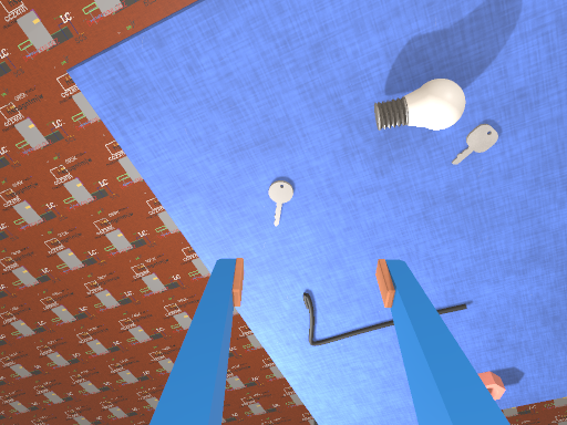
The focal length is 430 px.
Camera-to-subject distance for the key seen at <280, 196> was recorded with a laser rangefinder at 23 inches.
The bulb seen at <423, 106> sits 18 inches from the camera.
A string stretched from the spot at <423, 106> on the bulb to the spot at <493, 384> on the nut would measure 22 inches.
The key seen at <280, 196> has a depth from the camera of 23 inches.
